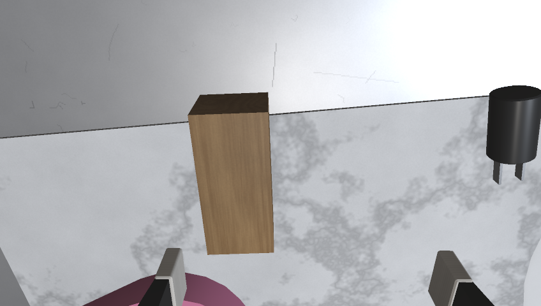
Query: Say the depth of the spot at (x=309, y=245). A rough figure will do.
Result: Around 25 centimeters.
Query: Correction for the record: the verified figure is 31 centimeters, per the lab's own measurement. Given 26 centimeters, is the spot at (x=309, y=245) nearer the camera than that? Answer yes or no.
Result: no
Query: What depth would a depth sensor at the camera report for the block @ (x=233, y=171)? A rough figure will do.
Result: The camera is 23 centimeters from the block @ (x=233, y=171).
